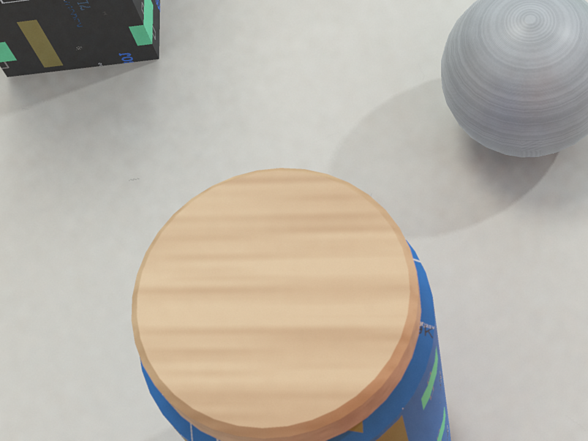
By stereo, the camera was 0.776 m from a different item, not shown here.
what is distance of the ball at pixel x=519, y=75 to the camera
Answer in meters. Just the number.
0.426

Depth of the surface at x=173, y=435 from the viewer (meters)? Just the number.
0.45

